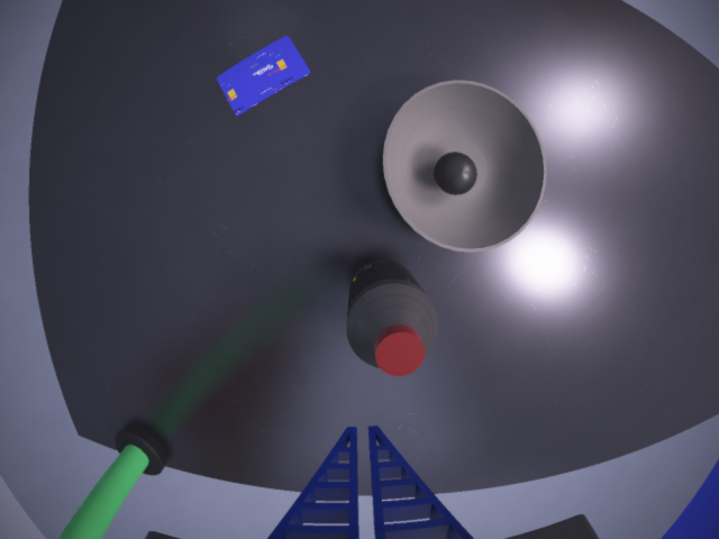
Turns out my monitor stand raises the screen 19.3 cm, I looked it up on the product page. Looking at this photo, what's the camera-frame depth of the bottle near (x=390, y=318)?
20.9 cm

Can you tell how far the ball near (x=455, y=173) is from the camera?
26.2 cm

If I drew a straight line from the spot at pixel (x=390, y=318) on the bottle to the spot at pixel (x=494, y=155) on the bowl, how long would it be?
20.3 cm

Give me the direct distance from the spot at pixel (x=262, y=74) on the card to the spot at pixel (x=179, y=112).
9.9 cm

